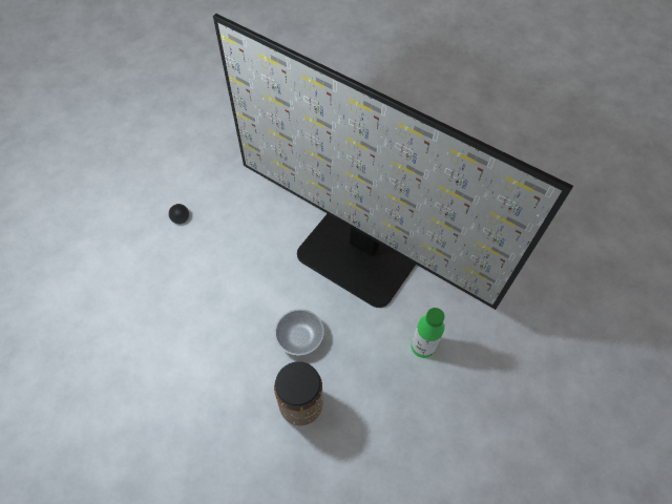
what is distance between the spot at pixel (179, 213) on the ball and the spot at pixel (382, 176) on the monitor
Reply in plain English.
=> ~18.8in
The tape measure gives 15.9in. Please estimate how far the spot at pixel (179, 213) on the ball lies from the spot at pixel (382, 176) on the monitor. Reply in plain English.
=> Based on your figure, 15.9in.
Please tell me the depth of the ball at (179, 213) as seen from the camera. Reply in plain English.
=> Depth: 38.1in.
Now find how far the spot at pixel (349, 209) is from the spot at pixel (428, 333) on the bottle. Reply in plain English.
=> 9in
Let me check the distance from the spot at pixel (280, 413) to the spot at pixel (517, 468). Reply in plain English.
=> 13.8in
